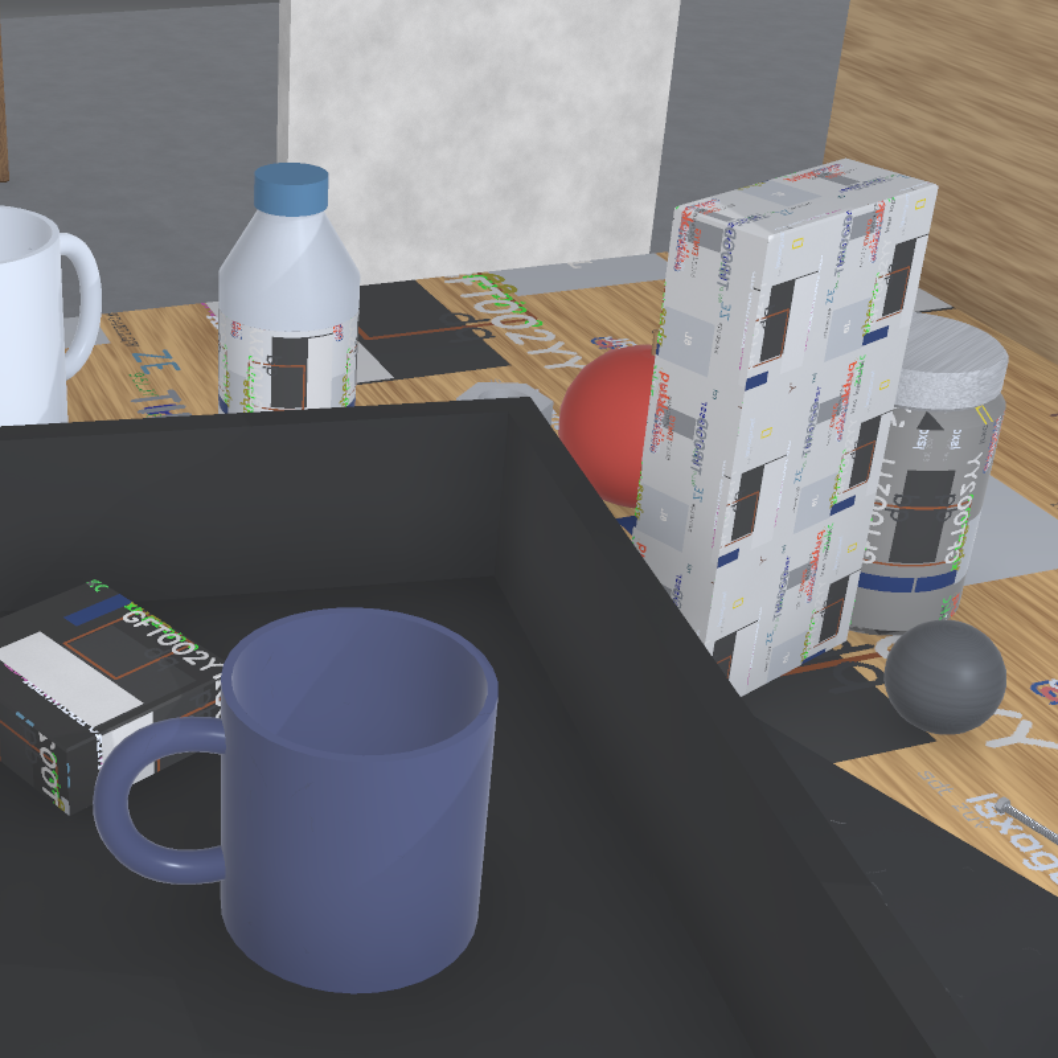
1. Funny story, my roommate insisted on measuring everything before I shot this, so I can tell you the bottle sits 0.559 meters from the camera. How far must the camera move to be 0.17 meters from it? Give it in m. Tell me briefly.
That would be 0.389 meters.
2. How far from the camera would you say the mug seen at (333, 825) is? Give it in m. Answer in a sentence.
The camera is separated from the mug seen at (333, 825) by 0.371 meters.
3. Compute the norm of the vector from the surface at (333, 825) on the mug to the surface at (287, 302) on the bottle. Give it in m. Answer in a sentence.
The distance from the surface at (333, 825) on the mug to the surface at (287, 302) on the bottle is 0.231 meters.
